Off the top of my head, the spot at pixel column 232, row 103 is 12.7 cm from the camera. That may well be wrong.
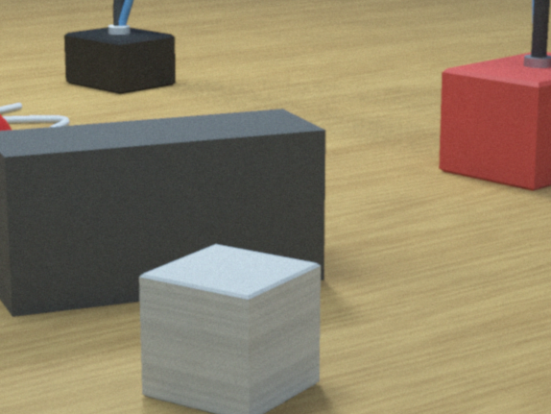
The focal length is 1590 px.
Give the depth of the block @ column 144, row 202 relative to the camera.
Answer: In camera coordinates, the block @ column 144, row 202 has a depth of 64.2 cm.
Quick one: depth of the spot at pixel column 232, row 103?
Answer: Measured from the camera, the spot at pixel column 232, row 103 is 105.8 cm away.
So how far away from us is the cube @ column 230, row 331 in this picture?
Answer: The camera is separated from the cube @ column 230, row 331 by 52.2 cm.
